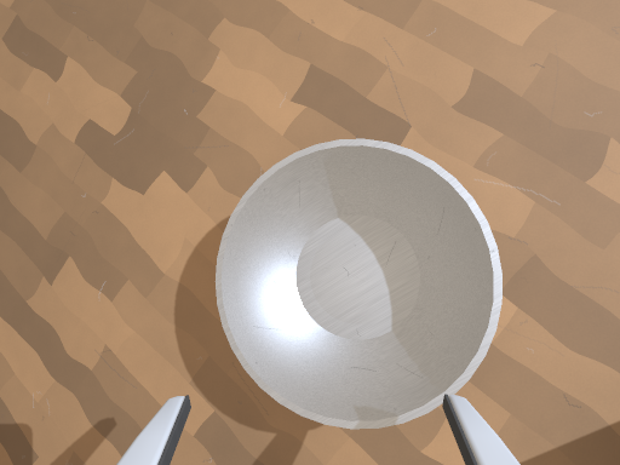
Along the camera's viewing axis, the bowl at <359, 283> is 0.182 m out.
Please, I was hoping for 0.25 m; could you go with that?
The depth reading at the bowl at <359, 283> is 0.182 m.
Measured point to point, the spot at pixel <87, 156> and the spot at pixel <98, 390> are 0.149 m apart.
